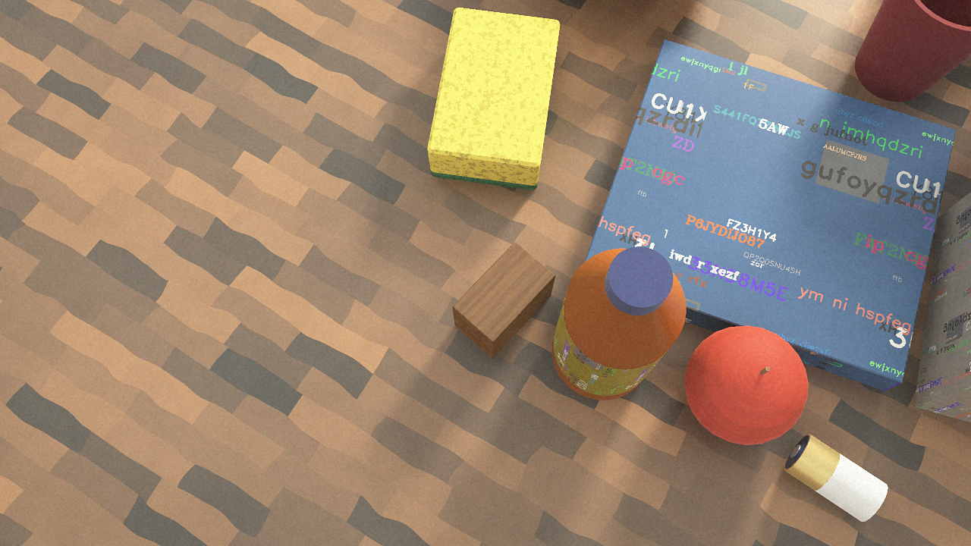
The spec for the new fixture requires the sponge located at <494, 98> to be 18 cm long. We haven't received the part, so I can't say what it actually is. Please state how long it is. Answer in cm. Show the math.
Depth ≈ 55.5 cm
Opposite edges: (480, 183), (504, 12)
Apparent span = √((504 - 480)² + (183 - 12)²) = 173 px
Focal length ≈ 830 px
Actual span = depth · apparent span / focal length = 55.5 · 173 / 830 = 11.6 cm
